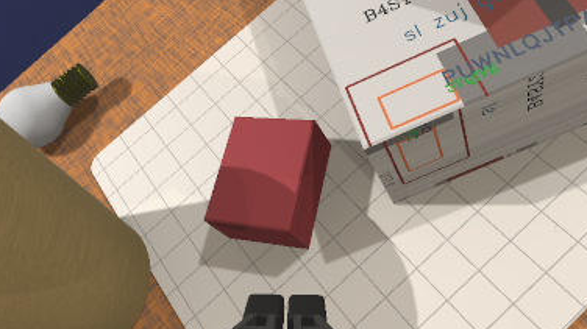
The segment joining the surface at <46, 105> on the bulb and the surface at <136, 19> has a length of 7.7 centimeters.
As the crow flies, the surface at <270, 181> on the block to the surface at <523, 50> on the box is 10.3 centimeters.
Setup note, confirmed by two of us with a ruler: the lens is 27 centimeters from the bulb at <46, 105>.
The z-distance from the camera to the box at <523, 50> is 16.6 centimeters.
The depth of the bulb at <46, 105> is 27 centimeters.
